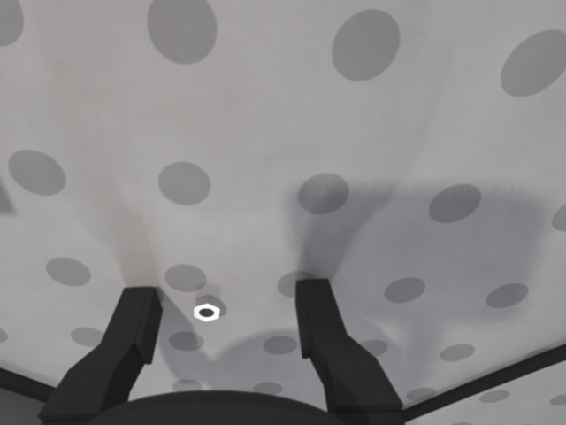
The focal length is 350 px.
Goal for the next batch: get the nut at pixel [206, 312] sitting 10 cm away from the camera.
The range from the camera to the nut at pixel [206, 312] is 14 cm.
